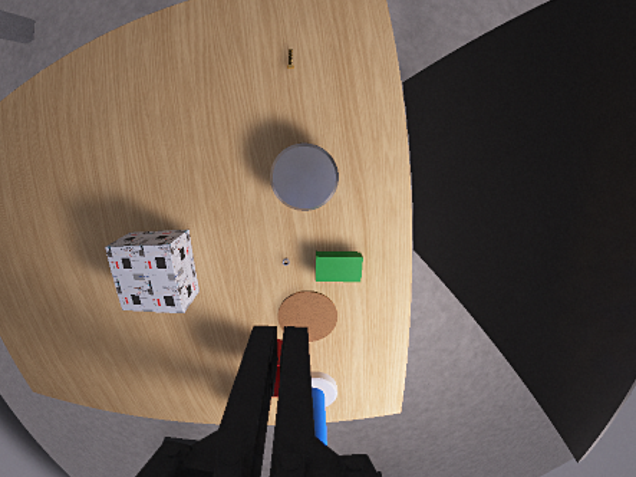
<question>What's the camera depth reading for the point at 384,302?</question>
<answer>45 cm</answer>
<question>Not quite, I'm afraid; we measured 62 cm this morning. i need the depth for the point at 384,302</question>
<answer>62 cm</answer>
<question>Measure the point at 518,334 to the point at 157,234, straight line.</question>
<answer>107 cm</answer>
